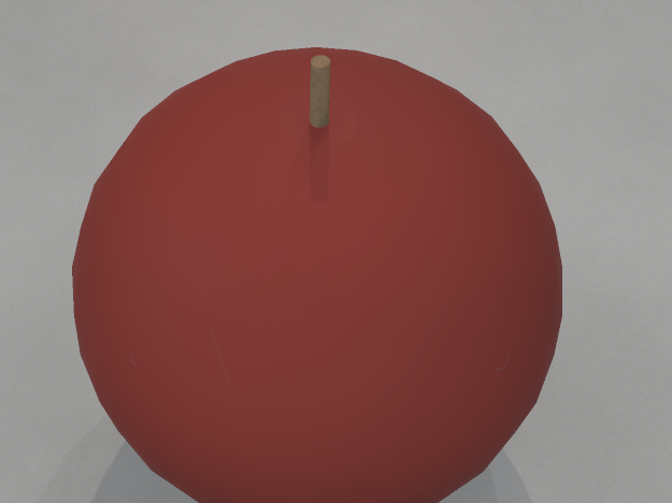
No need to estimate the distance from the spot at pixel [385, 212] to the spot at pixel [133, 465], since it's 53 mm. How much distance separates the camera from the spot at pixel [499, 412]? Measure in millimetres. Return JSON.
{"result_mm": 143}

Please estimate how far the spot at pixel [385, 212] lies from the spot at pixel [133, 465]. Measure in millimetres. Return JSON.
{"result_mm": 53}

